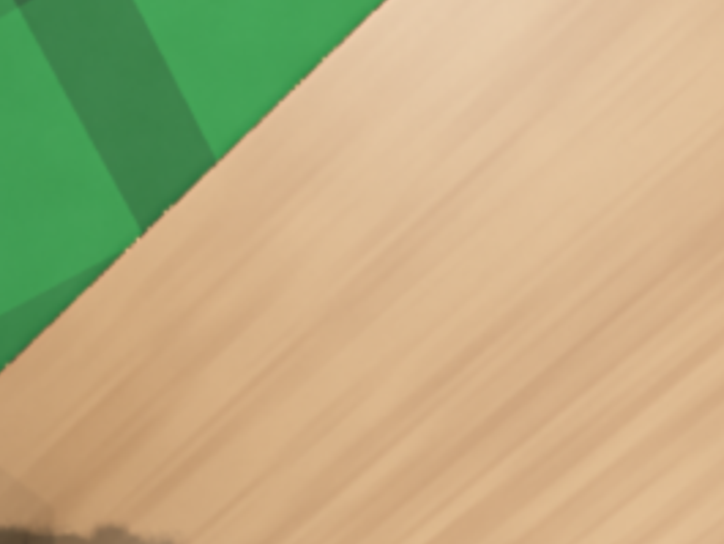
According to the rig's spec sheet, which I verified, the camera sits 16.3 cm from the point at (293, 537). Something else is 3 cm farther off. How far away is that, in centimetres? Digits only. 19.3
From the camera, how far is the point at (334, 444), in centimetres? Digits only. 16
